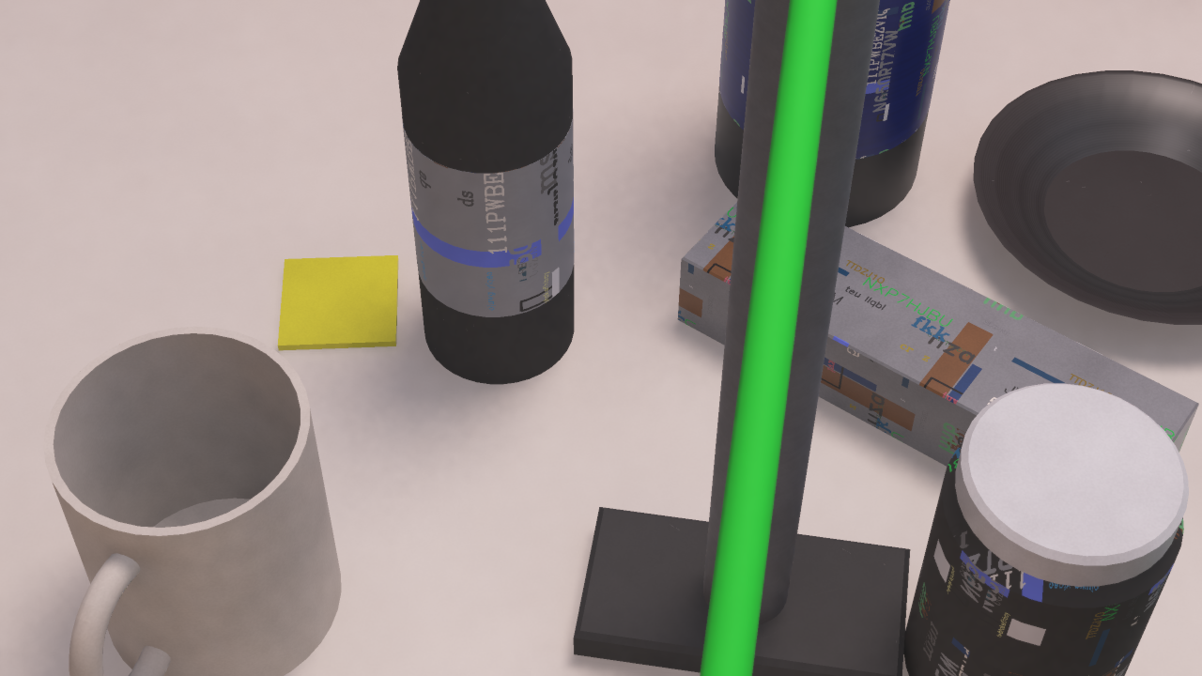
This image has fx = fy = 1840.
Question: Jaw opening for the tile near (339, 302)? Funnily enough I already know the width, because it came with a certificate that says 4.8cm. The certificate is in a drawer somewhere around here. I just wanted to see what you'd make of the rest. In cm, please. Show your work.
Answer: True span ≈ 4.8 cm (as stated)
There's nothing to calculate: the width is 4.8 cm.
